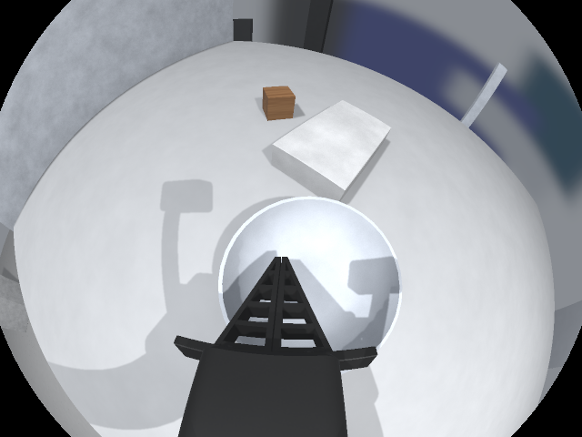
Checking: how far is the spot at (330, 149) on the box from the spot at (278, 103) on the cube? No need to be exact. Around 12 cm.
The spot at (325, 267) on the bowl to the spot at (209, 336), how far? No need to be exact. Around 12 cm.
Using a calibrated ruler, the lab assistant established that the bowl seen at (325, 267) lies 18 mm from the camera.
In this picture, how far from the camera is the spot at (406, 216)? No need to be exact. Around 22 cm.
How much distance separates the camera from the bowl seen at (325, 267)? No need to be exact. It looks closer to 18 cm, so I'd double-check that 18 mm.
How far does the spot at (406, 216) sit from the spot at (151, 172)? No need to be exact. Around 35 cm.
